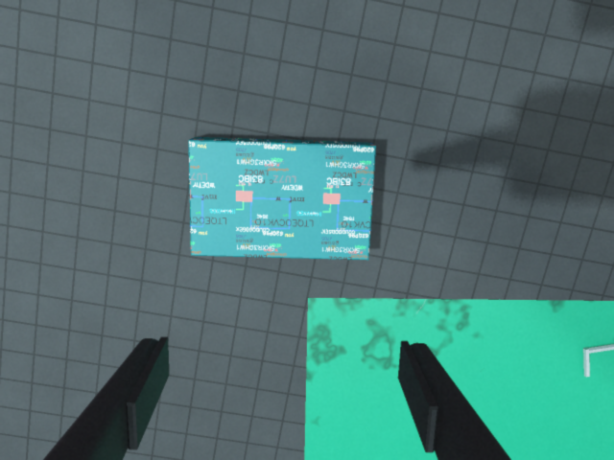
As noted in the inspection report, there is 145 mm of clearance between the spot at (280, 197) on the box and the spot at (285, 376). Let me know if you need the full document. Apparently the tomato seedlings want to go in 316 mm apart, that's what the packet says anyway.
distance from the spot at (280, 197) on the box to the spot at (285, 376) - 145 mm
